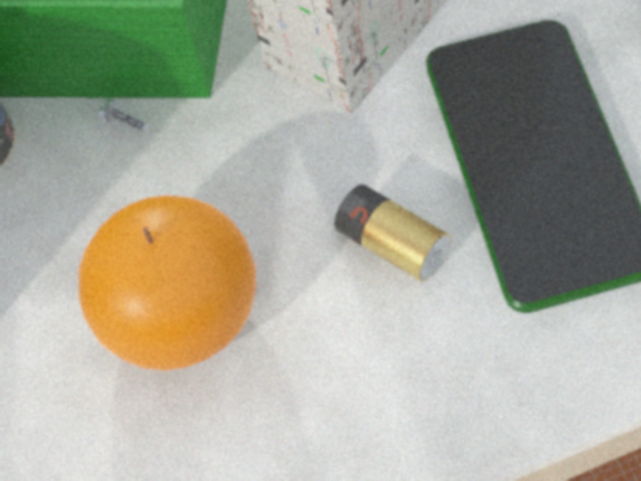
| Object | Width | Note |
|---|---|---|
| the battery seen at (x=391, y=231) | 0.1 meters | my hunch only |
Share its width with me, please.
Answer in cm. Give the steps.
Distance ≈ 68.5 cm
Edge pixels: (377, 255), (405, 209)
Span in pixels = √((405 − 377)² + (255 − 209)²) = 54 px
Focal length ≈ 1470 px
True span = distance × span in pixels ÷ focal length = 68.5 × 54 ÷ 1470 = 2.5 cm
